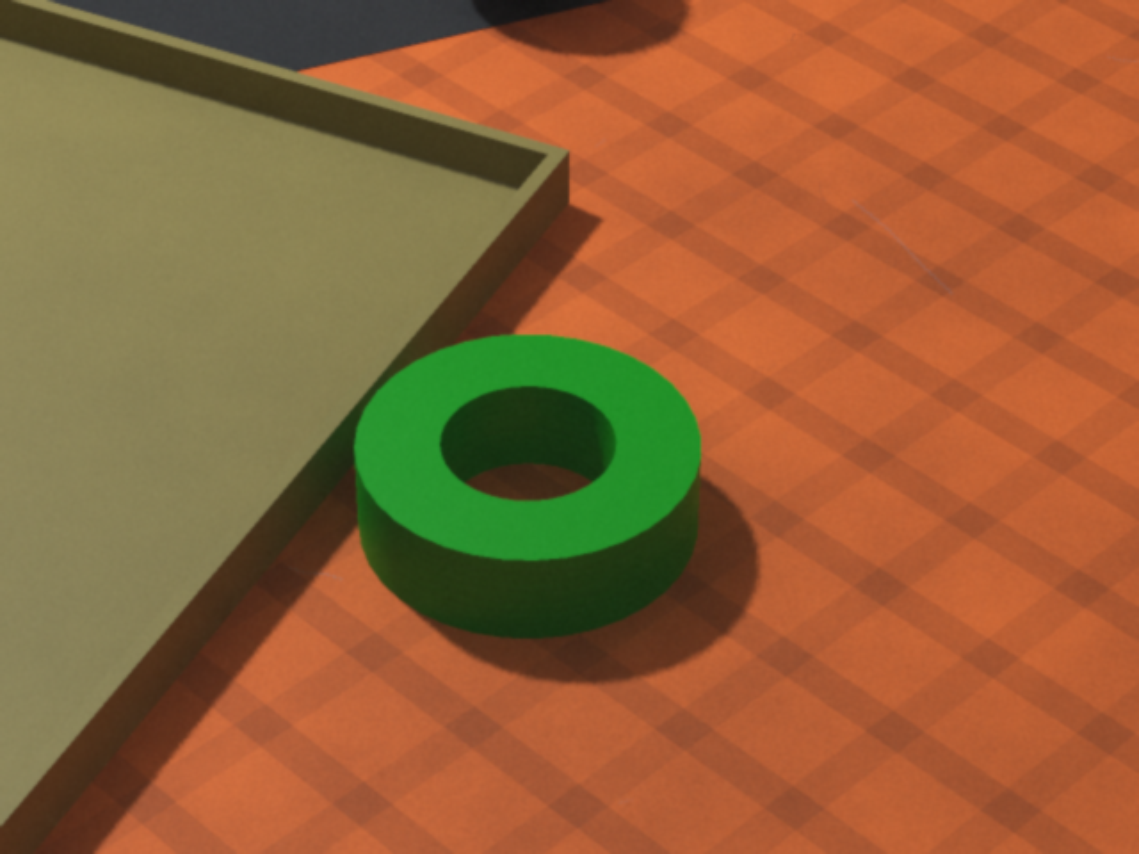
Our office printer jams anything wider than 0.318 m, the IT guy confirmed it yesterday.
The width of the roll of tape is 0.061 m.
